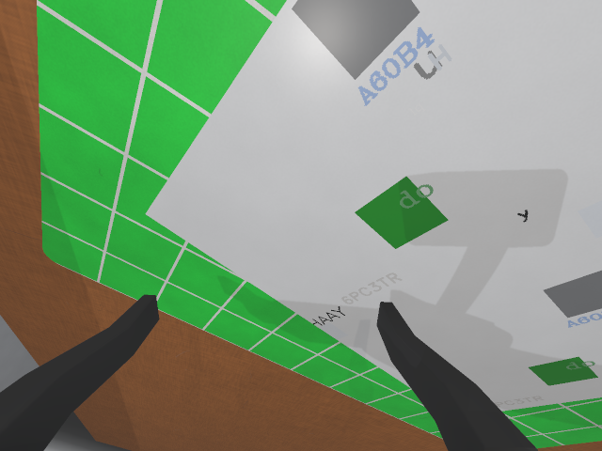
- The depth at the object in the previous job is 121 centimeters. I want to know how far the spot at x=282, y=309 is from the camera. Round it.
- 19 centimeters
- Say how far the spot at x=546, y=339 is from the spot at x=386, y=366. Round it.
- 10 centimeters
